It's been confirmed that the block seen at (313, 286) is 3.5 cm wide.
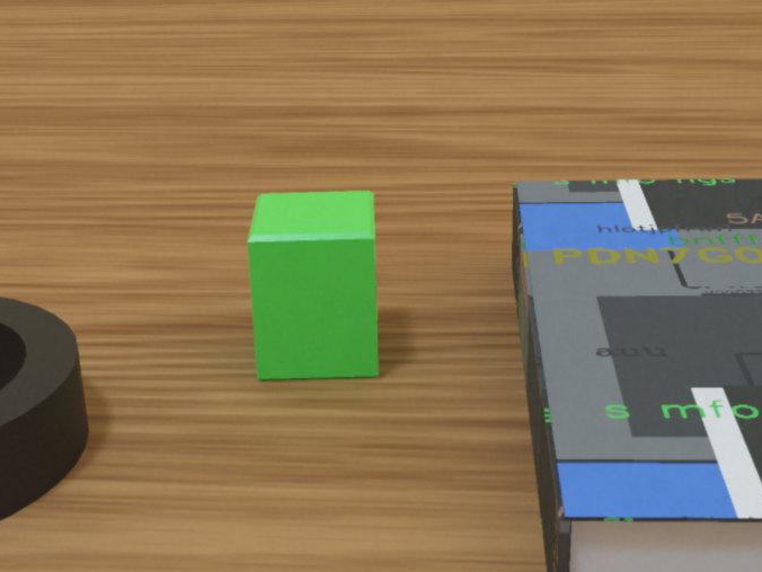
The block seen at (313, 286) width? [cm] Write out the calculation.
Actual span ≈ 3.5 cm, as given
Answer: 3.5 cm
